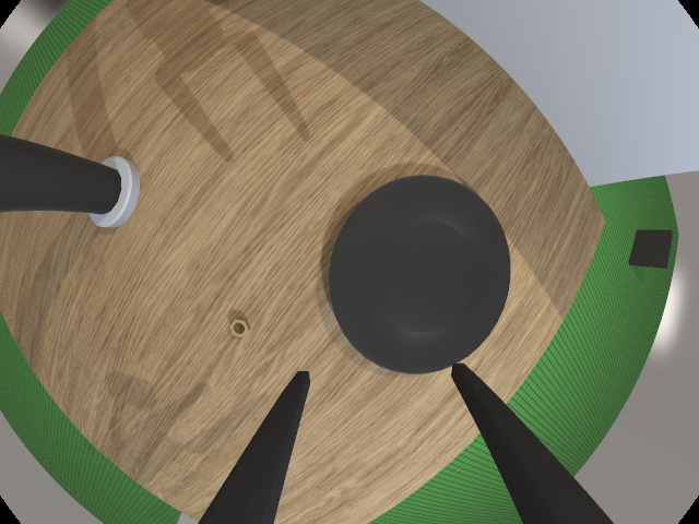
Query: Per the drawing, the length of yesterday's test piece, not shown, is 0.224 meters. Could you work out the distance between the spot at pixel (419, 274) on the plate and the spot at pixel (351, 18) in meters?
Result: 0.373
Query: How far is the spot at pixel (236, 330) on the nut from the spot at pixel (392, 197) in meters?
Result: 0.222
